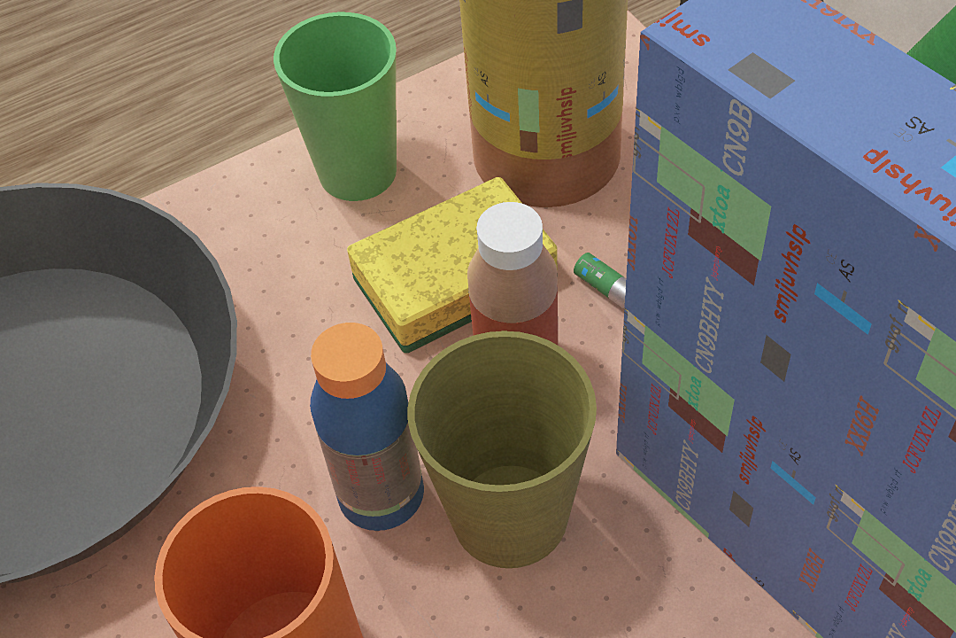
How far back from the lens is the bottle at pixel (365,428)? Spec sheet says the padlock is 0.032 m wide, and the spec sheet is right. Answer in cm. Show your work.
True span ≈ 3.9 cm
Edge pixels: (318, 435), (407, 417)
Span in the image = √((407 − 318)² + (435 − 417)²) = 91 px
Focal length ≈ 1290 px
Depth = focal length × true span ÷ span in the image = 1290 × 3.9 ÷ 91 = 55.3 cm
